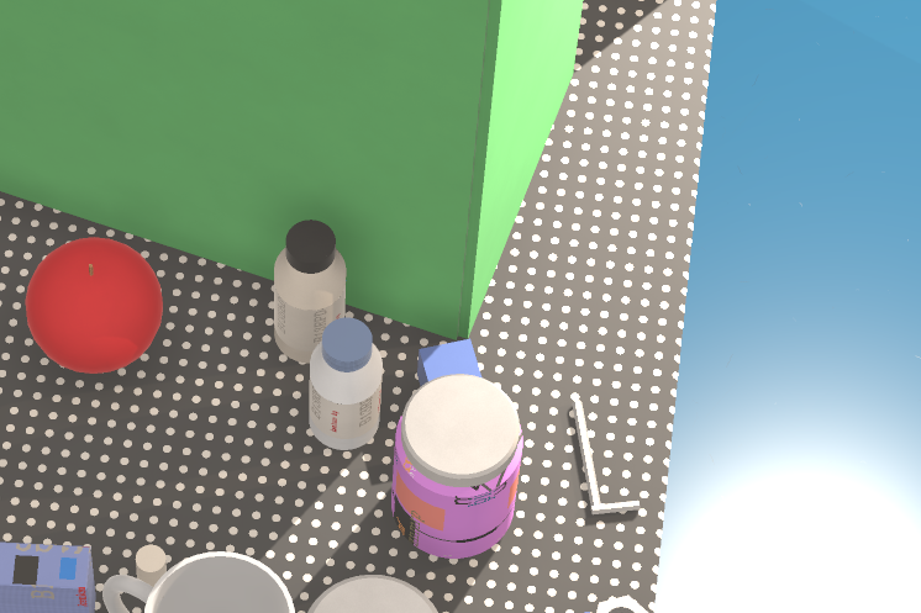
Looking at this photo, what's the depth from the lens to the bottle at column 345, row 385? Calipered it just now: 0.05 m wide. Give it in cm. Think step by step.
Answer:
Actual span = 5.0 cm (given)
Opposite edges: (310, 382), (381, 384)
Span in the image = √((381 − 310)² + (384 − 382)²) = 71 px
Focal length ≈ 3420 px
Distance from the camera = focal length × actual span ÷ span in the image = 3420 × 5.0 ÷ 71 = 240.8 cm
